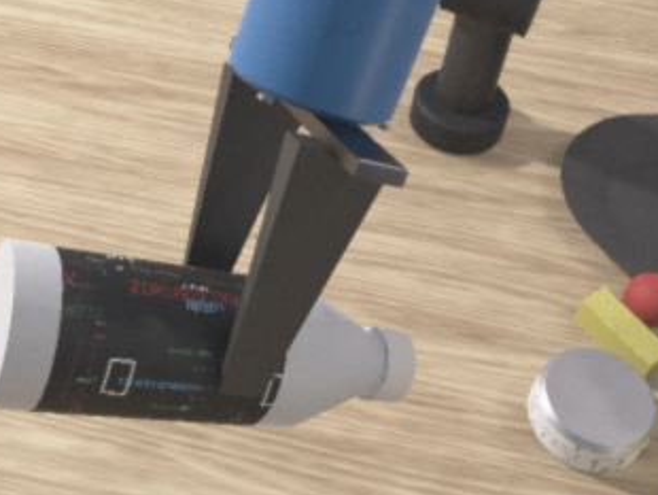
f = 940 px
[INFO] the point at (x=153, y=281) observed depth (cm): 31.6
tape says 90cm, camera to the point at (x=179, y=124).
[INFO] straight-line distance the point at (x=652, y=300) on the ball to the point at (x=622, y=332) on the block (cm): 3.8
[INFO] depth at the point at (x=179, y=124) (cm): 90
